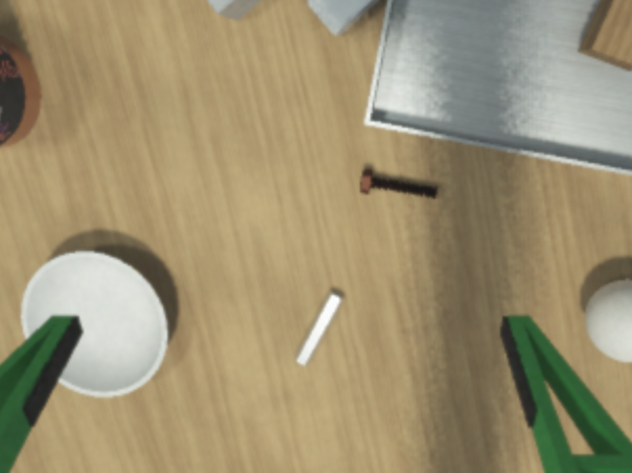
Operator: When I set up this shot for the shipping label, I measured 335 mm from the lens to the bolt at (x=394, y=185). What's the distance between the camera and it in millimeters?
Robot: 335 mm
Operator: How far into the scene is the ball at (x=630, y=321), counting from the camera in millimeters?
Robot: 300 mm
